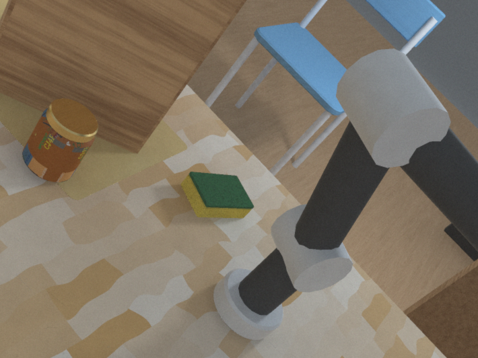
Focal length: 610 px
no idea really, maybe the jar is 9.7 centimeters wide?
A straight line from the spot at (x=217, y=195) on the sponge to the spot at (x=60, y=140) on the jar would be 30 centimeters long.
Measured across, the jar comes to 7.3 centimeters.
